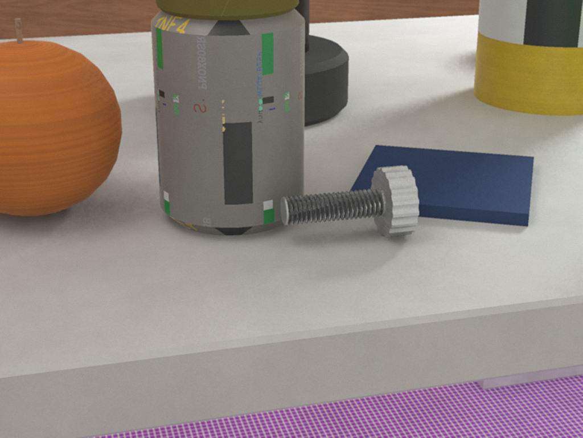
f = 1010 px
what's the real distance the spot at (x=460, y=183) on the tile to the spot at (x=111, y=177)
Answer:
Looks like 16.7 cm.
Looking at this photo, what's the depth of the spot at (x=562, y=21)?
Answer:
I'd estimate 56.9 cm.
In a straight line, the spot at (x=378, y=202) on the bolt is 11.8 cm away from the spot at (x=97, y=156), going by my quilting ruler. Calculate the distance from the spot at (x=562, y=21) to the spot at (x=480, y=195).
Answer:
It comes to 17 cm.
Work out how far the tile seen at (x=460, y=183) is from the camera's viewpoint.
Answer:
The camera is 46.4 cm from the tile seen at (x=460, y=183).
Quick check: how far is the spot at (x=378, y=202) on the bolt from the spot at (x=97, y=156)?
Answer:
Straight line: 11.8 cm.
